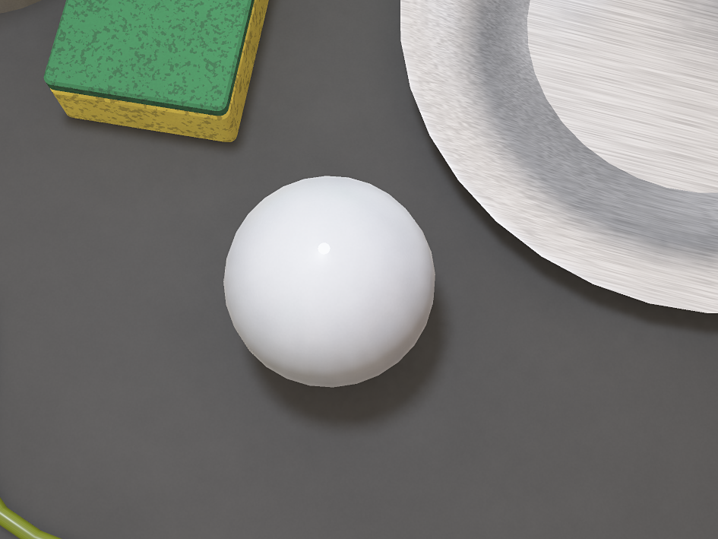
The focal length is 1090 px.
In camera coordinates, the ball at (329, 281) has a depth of 31.3 cm.
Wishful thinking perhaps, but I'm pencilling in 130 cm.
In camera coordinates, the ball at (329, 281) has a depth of 31.3 cm.
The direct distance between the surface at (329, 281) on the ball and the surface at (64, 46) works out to 13.9 cm.
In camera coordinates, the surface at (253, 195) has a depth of 39.2 cm.
